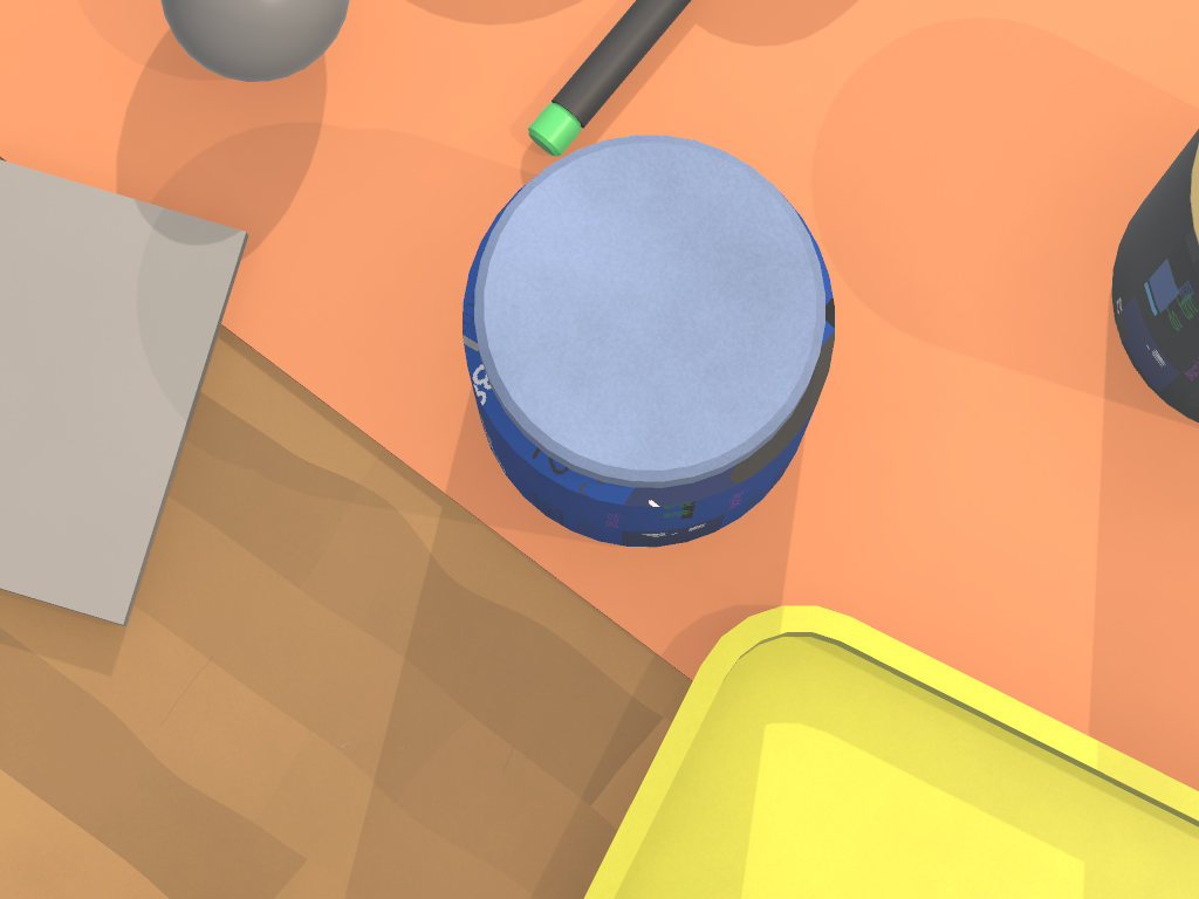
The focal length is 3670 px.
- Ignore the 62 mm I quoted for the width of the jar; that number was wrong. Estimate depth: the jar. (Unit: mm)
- The depth is 729 mm.
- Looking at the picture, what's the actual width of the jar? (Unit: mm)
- Looks like 75 mm.
